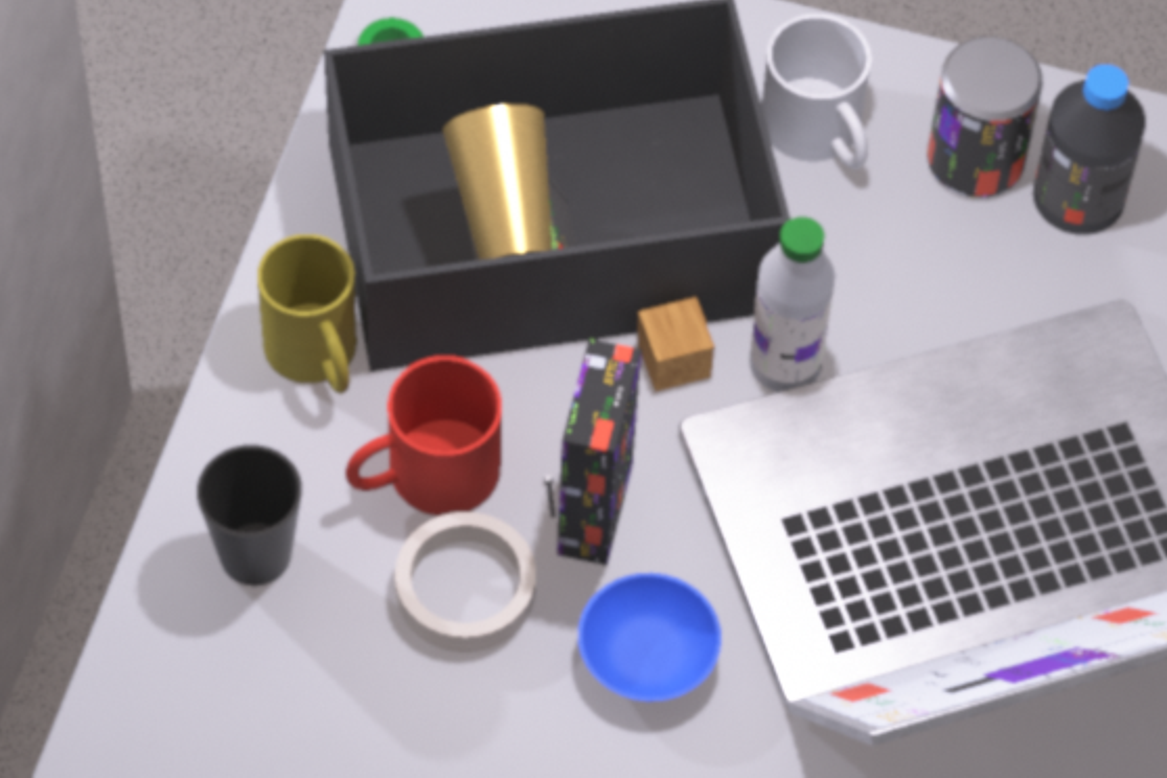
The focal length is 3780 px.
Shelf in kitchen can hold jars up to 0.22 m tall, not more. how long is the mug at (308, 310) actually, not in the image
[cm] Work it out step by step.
Distance ≈ 266.9 cm
Edge pixels: (303, 234), (310, 383)
Apparent size = √((310 - 303)² + (383 - 234)²) = 149 px
True size = distance × apparent size / focal length = 266.9 × 149 / 3780 = 10.5 cm
